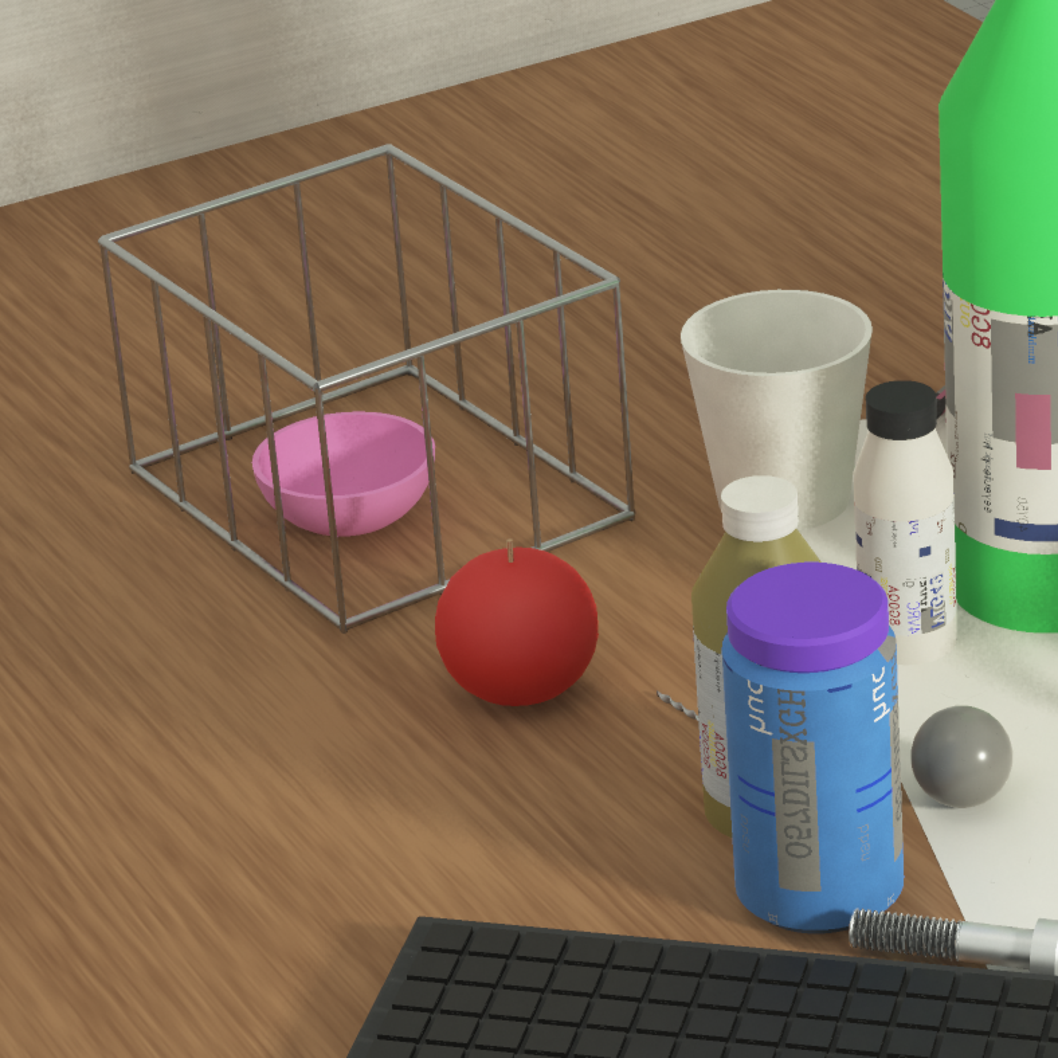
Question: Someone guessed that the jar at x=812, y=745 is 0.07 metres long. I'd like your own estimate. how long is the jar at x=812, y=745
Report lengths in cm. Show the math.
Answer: Distance from the camera ≈ 156.6 cm
Edges: (806, 562), (818, 931)
Size in the image = √((818 − 806)² + (931 − 562)²) = 369 px
Focal length ≈ 4050 px
True size = distance from the camera × size in the image / focal length = 156.6 × 369 / 4050 = 14.3 cm
